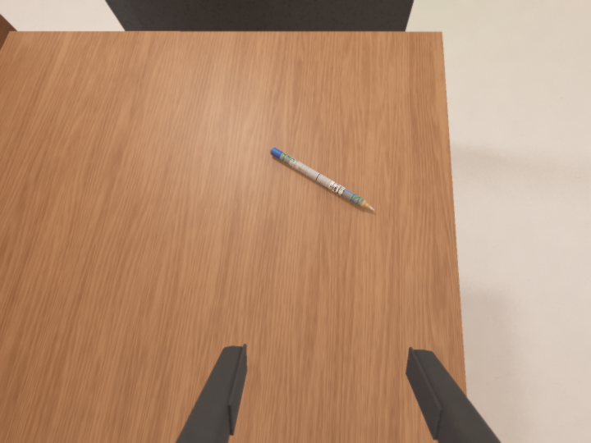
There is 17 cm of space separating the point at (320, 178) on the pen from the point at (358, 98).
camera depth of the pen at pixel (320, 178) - 50 cm
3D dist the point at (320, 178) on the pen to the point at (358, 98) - 17 cm
